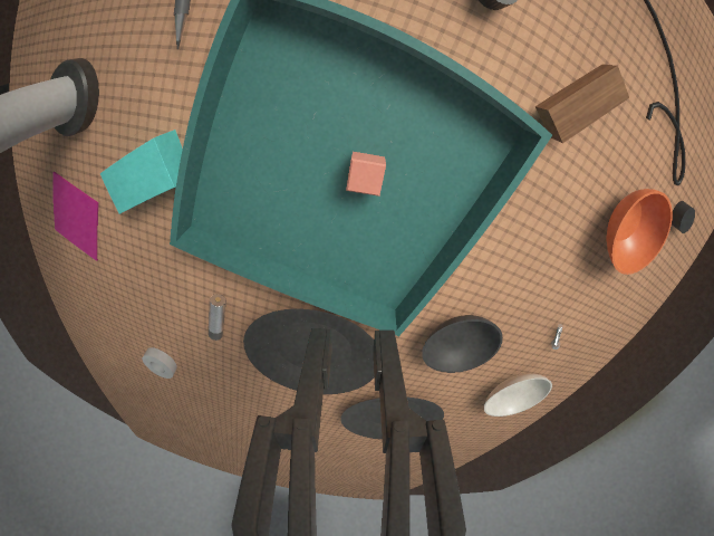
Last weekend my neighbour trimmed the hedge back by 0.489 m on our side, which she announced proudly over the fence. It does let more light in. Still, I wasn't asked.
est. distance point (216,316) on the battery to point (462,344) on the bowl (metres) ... 0.315
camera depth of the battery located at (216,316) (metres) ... 0.331
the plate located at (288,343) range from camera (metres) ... 0.376
